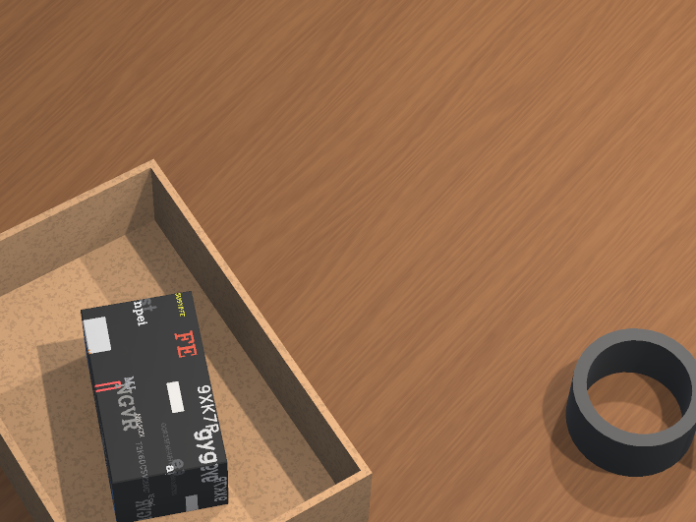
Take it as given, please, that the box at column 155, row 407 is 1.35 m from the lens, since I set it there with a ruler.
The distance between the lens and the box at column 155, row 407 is 1.35 m.
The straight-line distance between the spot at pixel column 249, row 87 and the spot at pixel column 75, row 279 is 0.18 m.
